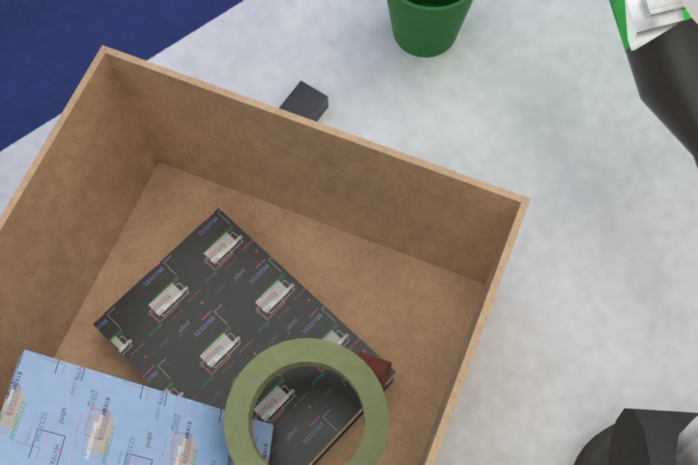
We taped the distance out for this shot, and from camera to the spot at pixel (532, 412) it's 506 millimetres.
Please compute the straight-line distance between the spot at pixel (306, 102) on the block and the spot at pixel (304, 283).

Around 121 millimetres.

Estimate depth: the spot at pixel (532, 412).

506 millimetres.

